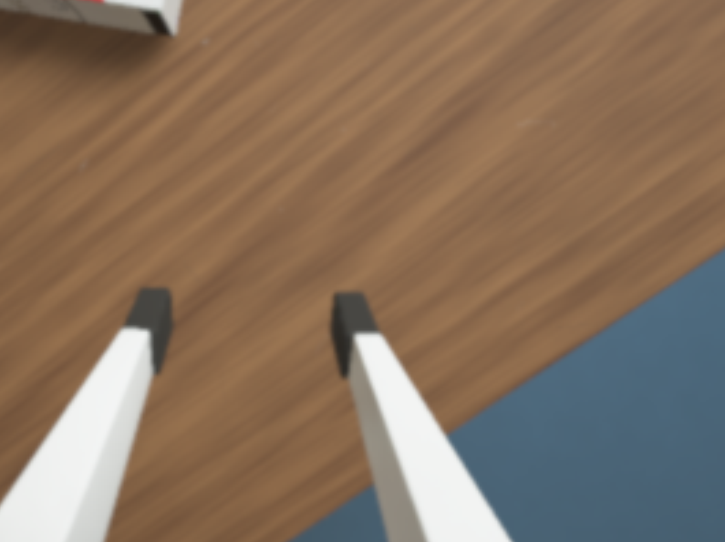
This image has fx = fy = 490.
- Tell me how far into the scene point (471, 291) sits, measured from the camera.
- 0.278 meters.
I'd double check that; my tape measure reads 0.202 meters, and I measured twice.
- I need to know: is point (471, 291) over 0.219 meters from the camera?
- No.
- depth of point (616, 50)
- 0.205 meters.
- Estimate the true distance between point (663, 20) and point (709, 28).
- 0.017 meters.
